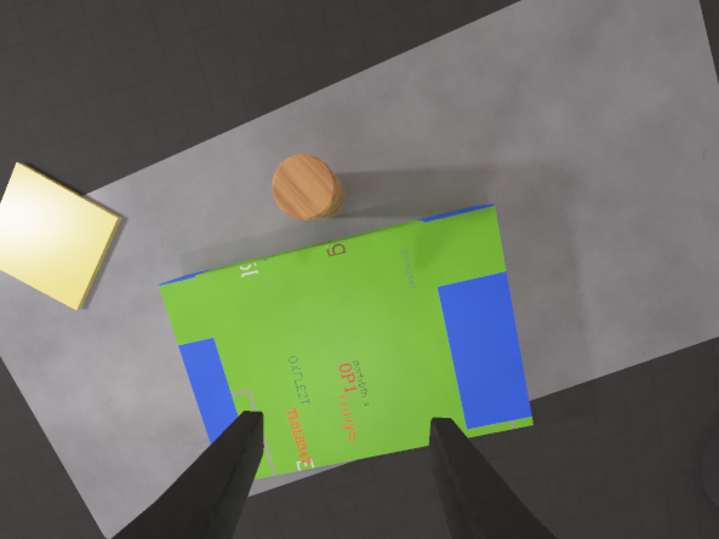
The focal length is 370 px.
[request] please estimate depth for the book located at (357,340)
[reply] It's roughly 219 mm from the lens.
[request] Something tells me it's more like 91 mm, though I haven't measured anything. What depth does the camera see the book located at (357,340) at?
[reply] It's roughly 219 mm from the lens.
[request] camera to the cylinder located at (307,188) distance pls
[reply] Depth: 157 mm.
